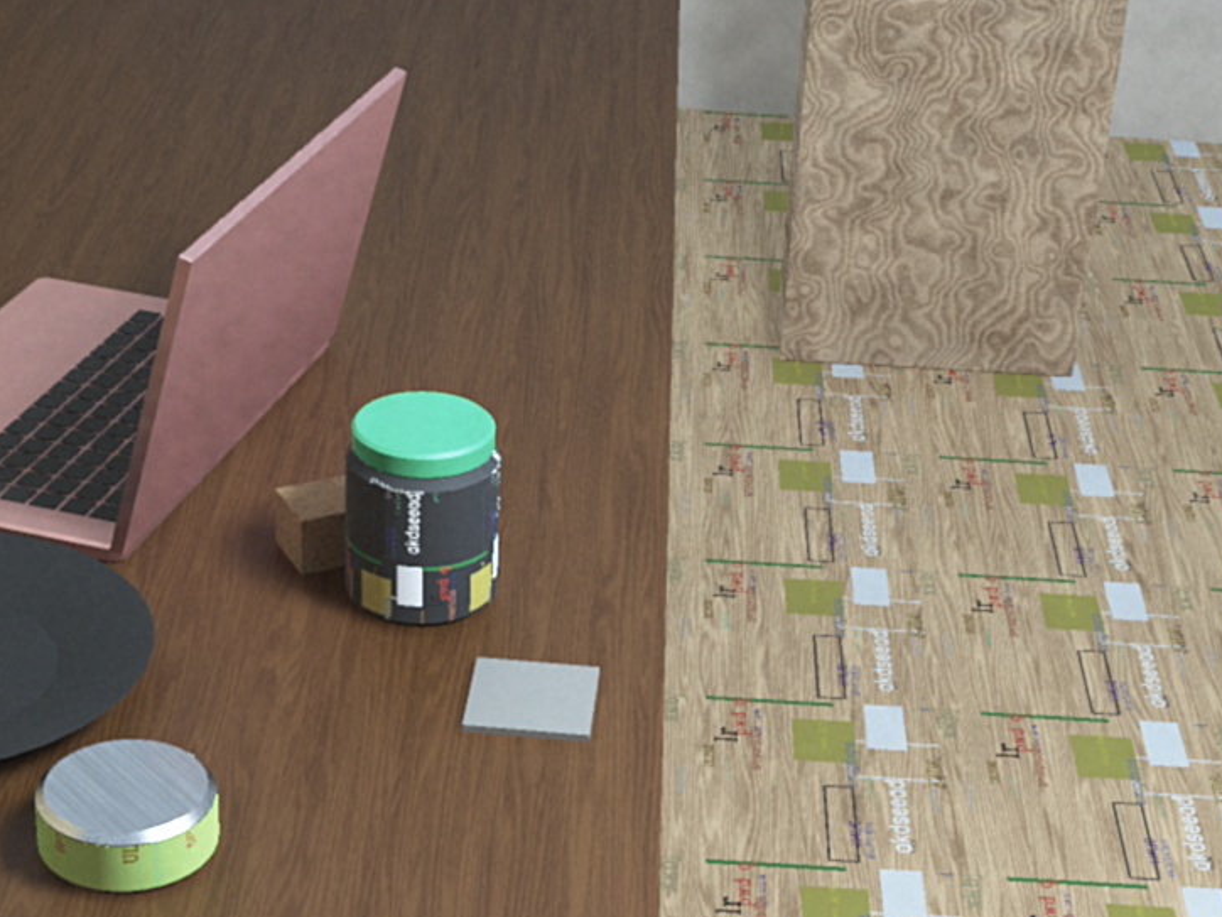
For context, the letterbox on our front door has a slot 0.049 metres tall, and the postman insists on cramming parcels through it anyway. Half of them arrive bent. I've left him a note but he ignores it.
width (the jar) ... 0.08 metres
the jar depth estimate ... 1.43 metres
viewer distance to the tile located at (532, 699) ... 1.41 metres
